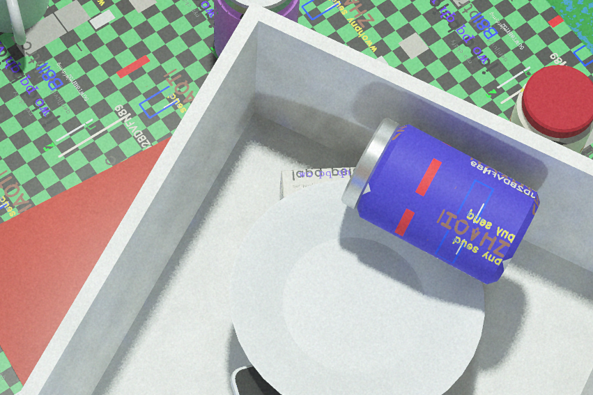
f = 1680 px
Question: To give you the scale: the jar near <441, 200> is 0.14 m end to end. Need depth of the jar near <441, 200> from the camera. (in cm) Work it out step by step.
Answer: Physical span ≈ 14.0 cm (your figure)
Opposite edges: (361, 158), (520, 242)
Apparent span = sqrt((520 - 361)^2 + (242 - 158)^2) = 180 px
Depth = focal length * physical span / apparent span = 1680 * 14.0 / 180 = 130.7 cm
